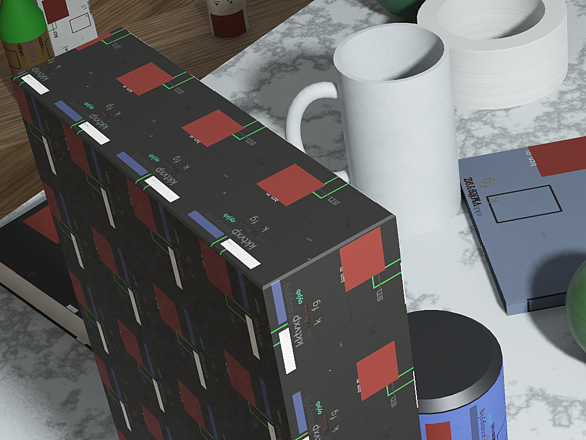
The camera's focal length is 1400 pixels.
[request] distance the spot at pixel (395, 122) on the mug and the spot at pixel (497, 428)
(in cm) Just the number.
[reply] 26
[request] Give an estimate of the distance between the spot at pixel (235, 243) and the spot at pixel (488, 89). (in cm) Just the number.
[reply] 54.1
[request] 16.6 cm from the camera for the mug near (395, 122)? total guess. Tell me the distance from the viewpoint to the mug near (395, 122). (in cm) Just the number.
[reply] 83.3
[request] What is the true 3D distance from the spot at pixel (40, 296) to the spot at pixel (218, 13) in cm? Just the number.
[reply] 109.7
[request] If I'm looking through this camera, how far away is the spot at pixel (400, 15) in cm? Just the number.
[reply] 108.7
